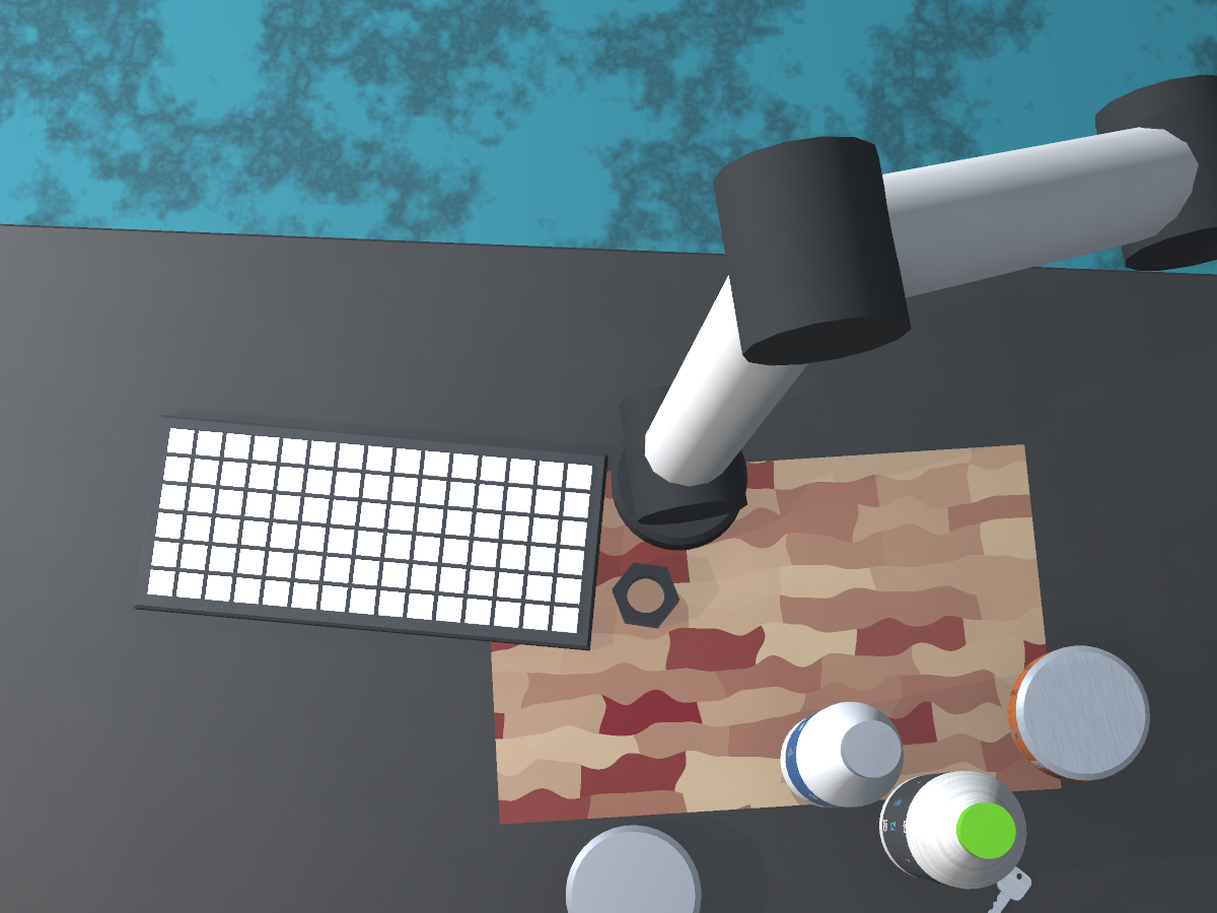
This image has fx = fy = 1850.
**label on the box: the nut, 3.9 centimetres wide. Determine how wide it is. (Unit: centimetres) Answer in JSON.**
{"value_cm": 3.9}

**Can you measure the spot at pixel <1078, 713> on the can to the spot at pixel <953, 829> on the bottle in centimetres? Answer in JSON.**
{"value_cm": 16.6}

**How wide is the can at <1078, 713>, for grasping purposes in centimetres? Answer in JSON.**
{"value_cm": 7.9}

